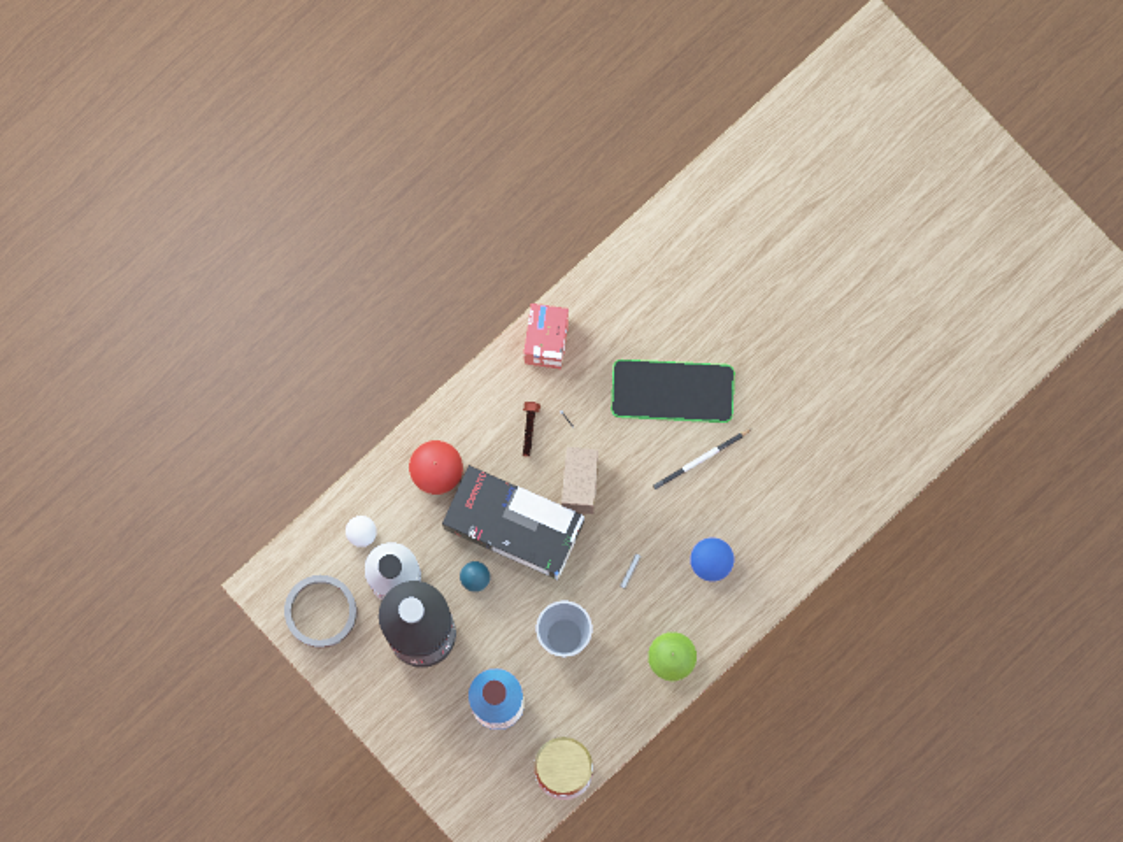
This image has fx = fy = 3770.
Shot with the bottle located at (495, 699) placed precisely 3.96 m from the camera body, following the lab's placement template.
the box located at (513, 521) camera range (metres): 4.1
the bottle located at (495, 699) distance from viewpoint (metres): 3.96
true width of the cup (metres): 0.06
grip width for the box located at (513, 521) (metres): 0.07
